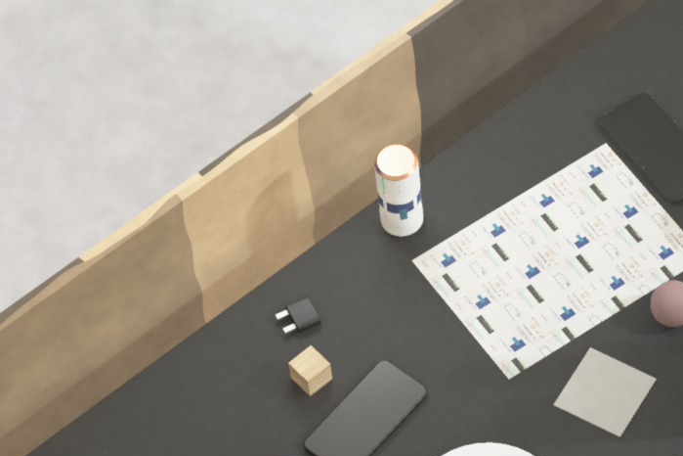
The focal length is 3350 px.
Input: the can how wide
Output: 0.05 meters
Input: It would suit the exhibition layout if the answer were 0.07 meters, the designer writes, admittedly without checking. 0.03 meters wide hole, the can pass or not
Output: no
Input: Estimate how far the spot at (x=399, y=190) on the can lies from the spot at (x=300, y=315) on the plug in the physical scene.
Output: 0.2 meters
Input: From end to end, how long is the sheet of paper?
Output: 0.29 meters
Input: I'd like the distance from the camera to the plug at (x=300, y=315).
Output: 4.1 meters
